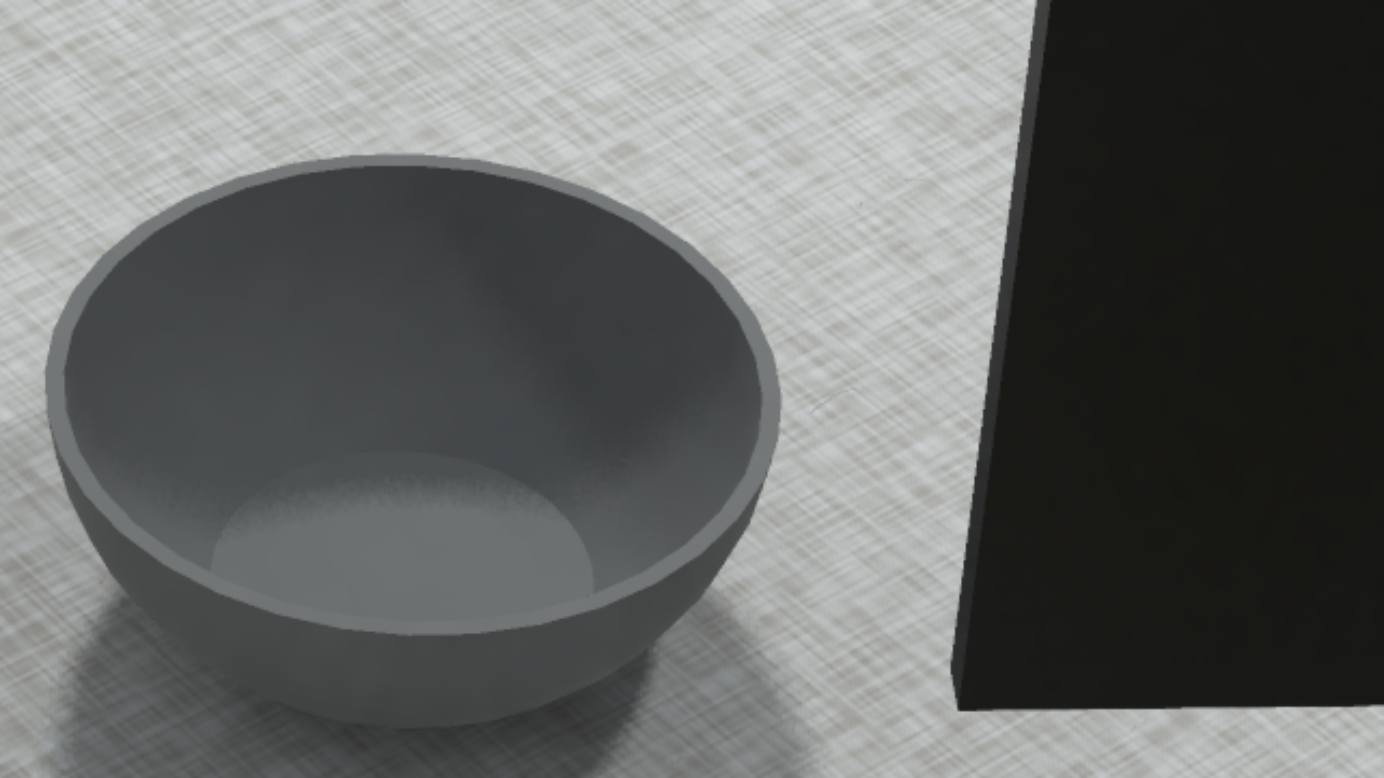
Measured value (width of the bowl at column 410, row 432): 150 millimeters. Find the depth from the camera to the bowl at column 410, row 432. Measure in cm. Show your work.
True span ≈ 15.0 cm (given)
Edge pixels: (52, 440), (777, 440)
Span in pixels = 777 - 52 = 725 px
Focal length ≈ 6440 px
Depth = focal length × true span / span in pixels = 6440 × 15.0 / 725 = 133.2 cm
